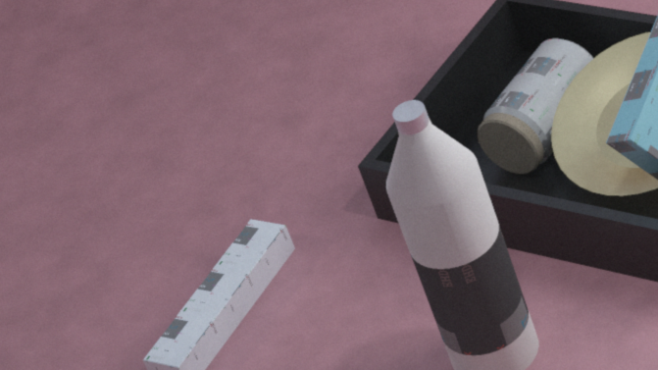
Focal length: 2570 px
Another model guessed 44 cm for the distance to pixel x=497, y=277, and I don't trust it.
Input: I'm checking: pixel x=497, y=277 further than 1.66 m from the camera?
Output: Yes
